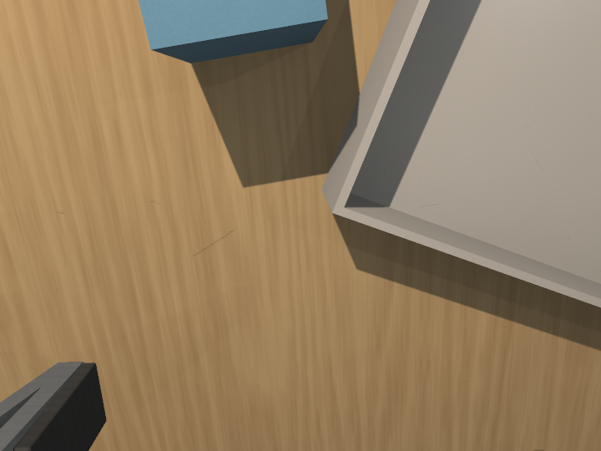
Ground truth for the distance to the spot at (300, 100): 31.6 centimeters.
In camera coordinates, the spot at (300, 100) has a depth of 31.6 centimeters.
